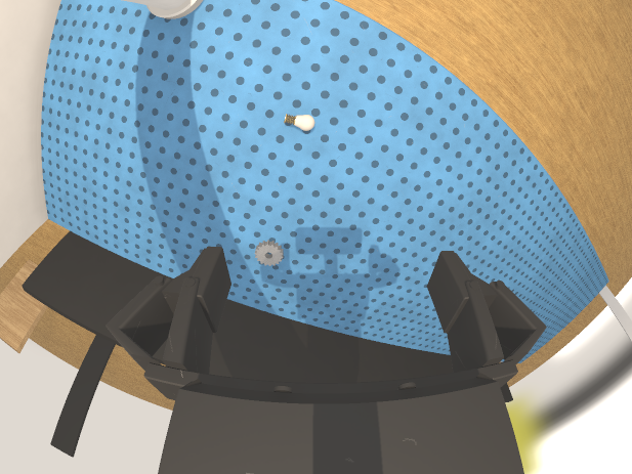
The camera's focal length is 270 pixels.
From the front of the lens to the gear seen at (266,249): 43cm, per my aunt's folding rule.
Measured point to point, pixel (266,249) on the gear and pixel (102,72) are 39.7cm apart.
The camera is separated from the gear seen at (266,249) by 43cm.
